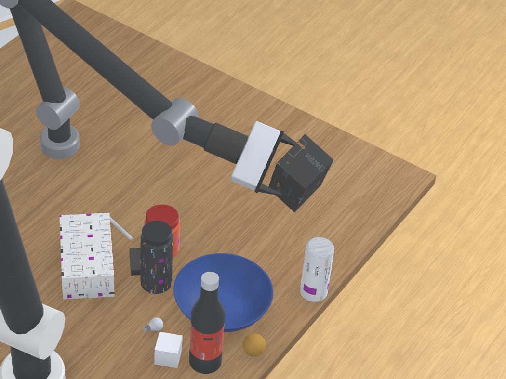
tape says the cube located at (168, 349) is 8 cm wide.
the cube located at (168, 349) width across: 8 cm.
